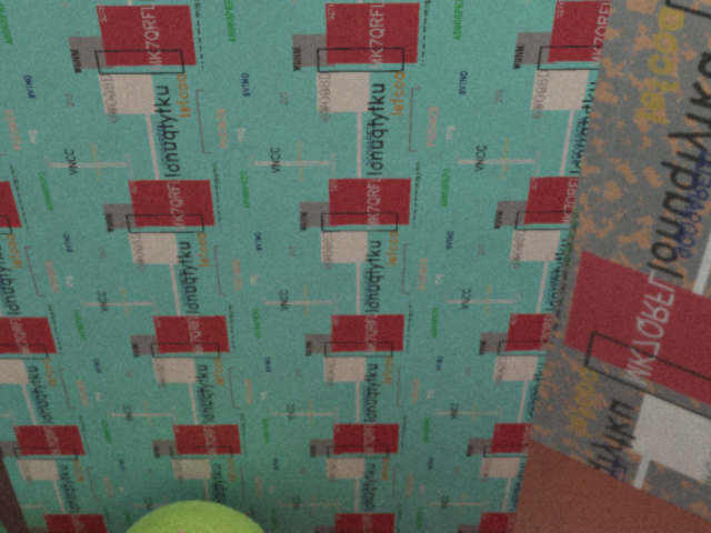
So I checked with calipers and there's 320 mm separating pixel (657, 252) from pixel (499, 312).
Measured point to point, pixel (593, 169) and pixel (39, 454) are 385 mm apart.
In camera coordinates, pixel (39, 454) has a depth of 504 mm.
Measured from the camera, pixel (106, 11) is 344 mm away.
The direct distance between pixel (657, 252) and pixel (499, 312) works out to 320 mm.
